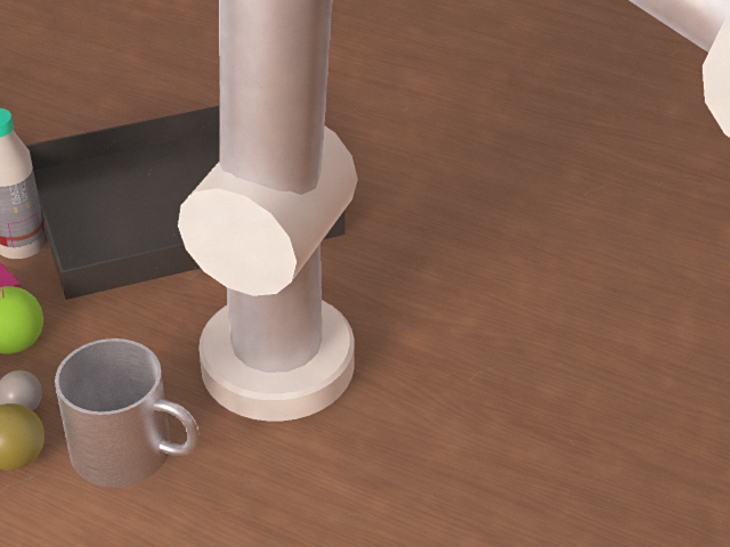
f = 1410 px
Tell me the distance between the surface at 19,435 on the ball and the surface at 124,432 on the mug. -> Around 94 millimetres.
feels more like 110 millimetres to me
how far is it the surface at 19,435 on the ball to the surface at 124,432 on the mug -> The distance is about 94 millimetres.
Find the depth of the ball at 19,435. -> Estimated at 1171 millimetres.
